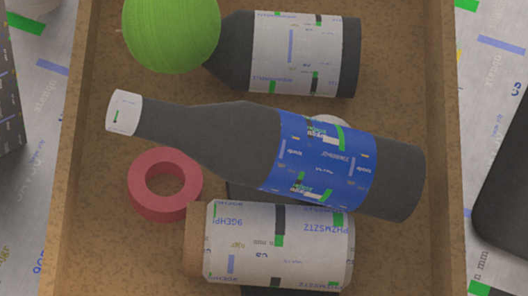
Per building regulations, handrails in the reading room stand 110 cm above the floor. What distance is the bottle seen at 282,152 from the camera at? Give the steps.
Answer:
Physical size: about 5.8 cm
Edge pixels: (255, 187), (275, 108)
Size in pixels = sqrt((275 - 255)^2 + (187 - 108)^2) = 81 px
Focal length: about 1270 px
Depth = focal length * physical size / size in pixels = 1270 * 5.8 / 81 = 90.9 cm
